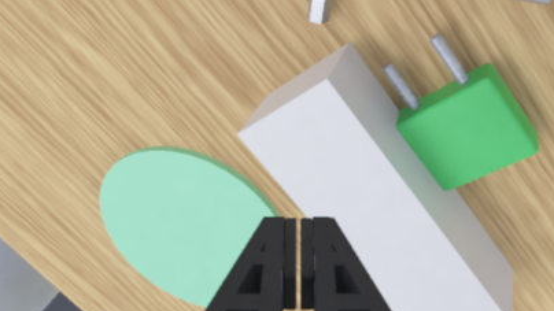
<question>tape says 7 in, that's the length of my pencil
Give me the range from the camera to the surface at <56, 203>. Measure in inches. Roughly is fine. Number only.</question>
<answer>12</answer>
